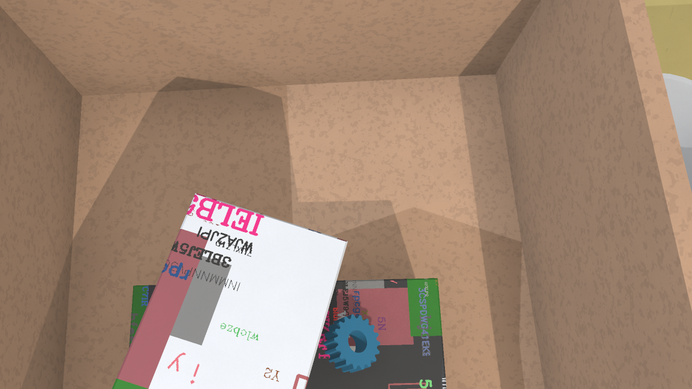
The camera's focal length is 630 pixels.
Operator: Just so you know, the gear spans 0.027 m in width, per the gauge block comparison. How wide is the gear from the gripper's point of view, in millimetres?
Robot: 27 mm
